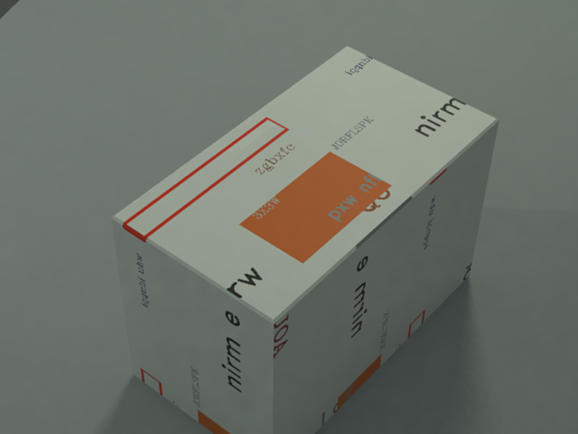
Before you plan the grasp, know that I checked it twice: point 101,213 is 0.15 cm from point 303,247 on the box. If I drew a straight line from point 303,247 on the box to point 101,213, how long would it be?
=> About 0.15 meters, going by the photo. Is 0.15 cm a typo?
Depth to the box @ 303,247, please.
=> 0.34 meters
